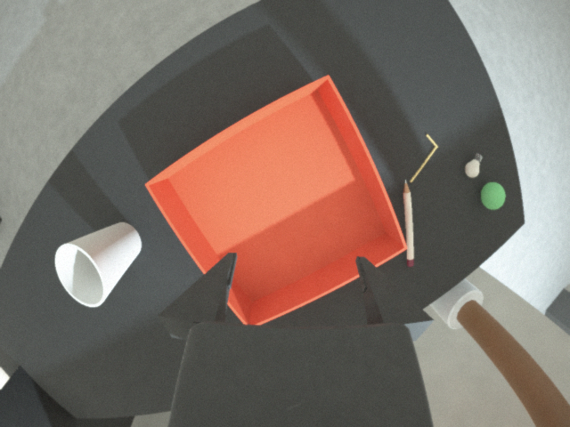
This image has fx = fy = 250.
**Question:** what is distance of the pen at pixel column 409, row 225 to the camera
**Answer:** 312mm.

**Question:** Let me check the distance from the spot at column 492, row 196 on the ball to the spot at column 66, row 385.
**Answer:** 1126mm.

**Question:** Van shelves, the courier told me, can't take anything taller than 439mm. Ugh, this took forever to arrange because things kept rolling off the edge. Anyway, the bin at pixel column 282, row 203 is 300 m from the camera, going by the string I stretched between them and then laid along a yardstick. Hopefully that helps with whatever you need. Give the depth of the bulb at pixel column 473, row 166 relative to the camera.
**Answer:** 283mm.

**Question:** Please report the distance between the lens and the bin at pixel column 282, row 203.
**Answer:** Roughly 302mm. The 300 m figure must have the wrong number or unit.

